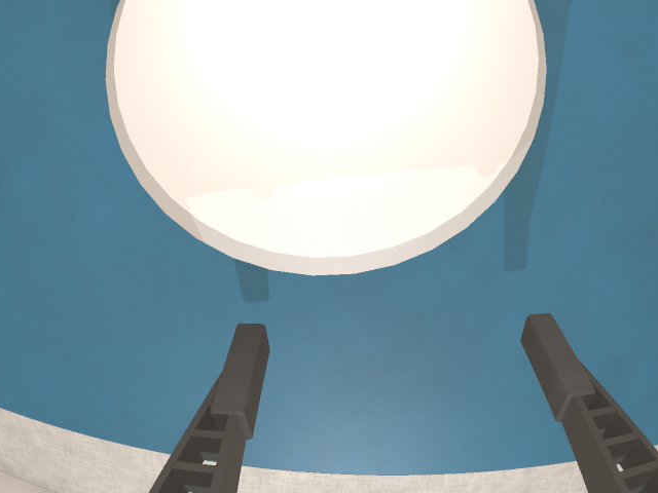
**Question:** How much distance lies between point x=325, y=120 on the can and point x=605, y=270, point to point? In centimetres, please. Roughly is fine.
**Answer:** approximately 10 centimeters

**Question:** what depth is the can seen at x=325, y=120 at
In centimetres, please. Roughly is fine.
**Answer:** approximately 7 centimeters

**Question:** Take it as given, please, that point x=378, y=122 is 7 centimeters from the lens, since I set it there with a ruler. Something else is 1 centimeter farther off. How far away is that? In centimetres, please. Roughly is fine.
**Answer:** 8 centimeters

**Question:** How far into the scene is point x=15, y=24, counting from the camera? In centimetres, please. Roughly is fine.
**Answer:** approximately 10 centimeters

